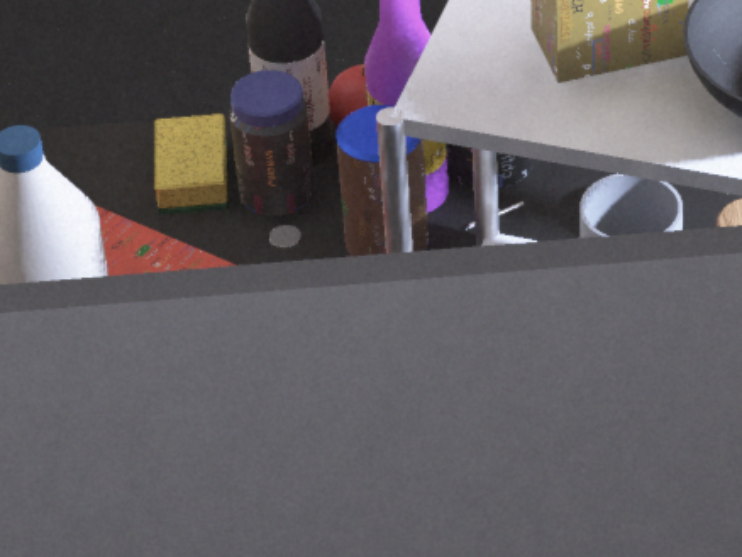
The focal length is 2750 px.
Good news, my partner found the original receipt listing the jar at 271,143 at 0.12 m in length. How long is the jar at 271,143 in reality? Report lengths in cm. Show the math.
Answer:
Actual span = 12.0 cm (as stated)
No estimate is needed, so the answer is 12.0 cm.
